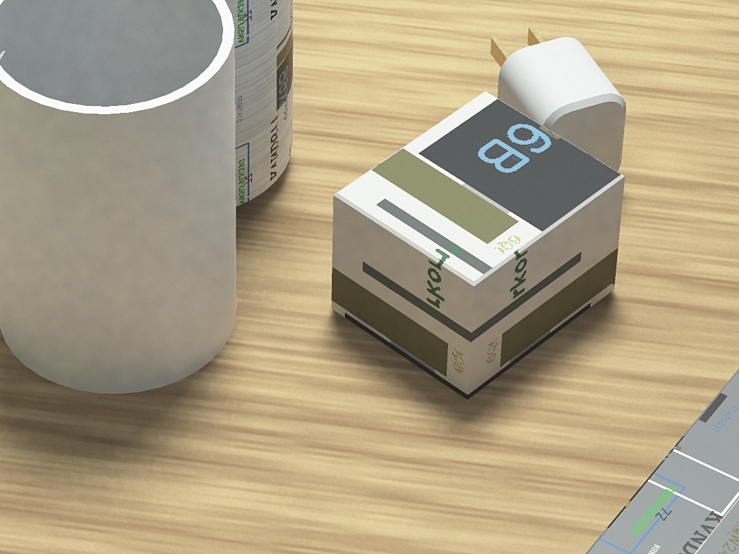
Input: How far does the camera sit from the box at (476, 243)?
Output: 968 mm.
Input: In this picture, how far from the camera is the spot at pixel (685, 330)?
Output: 1010 mm.
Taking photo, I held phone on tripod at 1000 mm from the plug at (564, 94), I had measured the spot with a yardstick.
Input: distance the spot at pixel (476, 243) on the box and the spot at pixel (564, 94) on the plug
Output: 78 mm.
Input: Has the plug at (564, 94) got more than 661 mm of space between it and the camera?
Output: Yes.
